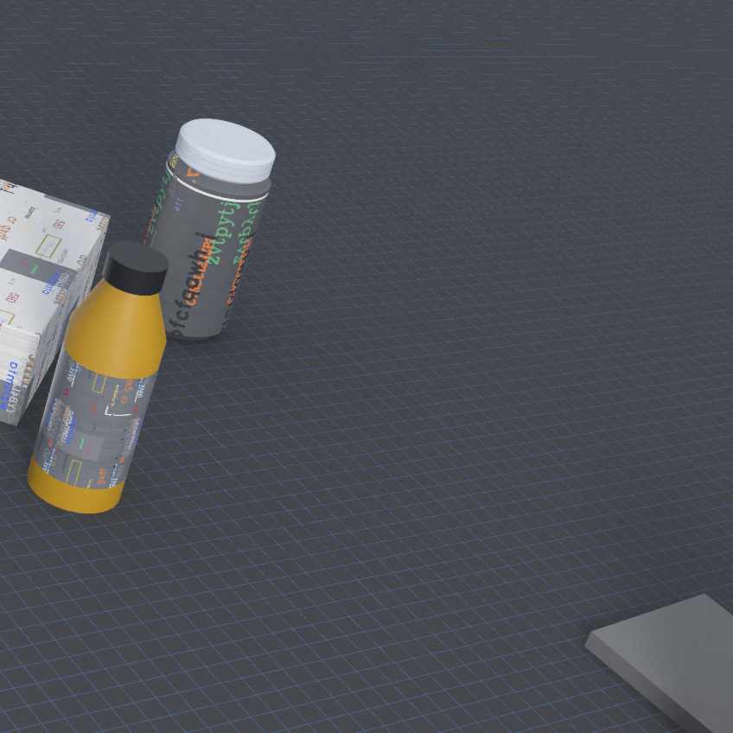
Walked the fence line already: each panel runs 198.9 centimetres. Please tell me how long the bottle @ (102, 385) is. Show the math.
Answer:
Distance ≈ 105.3 cm
Endpoints: (66, 509), (142, 244)
Apparent size = √((142 - 66)² + (509 - 244)²) = 276 px
Focal length ≈ 2130 px
True size = distance · apparent size / focal length = 105.3 · 276 / 2130 = 13.6 cm
